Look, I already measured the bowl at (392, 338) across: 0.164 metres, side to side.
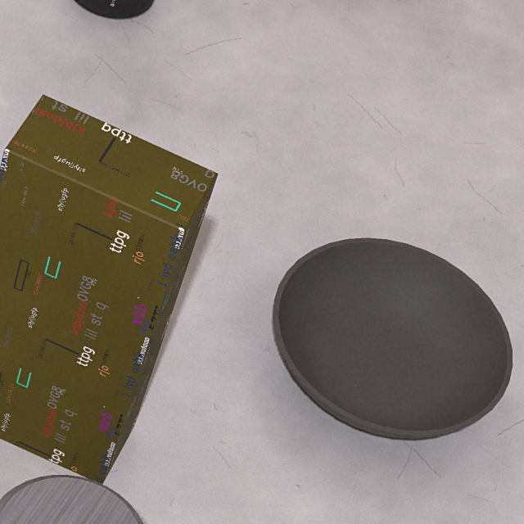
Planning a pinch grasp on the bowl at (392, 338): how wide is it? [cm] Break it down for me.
Physical size ≈ 16.4 cm (from the question)
So the width is 16.4 cm.
